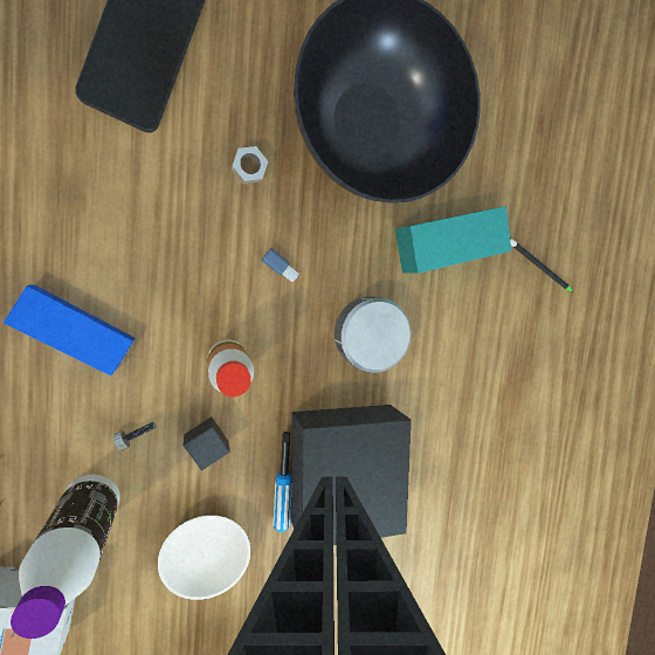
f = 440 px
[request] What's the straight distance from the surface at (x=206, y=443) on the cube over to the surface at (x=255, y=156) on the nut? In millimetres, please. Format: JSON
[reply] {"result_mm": 300}
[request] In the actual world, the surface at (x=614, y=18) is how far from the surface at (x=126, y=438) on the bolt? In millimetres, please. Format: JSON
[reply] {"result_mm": 776}
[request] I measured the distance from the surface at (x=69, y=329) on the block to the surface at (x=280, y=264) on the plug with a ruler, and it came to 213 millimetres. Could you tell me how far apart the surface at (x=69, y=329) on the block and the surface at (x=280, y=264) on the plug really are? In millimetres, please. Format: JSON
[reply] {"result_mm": 213}
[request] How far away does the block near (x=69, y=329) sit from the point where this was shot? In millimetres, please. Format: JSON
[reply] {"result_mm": 418}
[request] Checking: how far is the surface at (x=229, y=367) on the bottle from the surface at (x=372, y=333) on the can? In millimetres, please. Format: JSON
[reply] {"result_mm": 172}
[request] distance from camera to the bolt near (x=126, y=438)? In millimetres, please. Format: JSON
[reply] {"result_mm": 452}
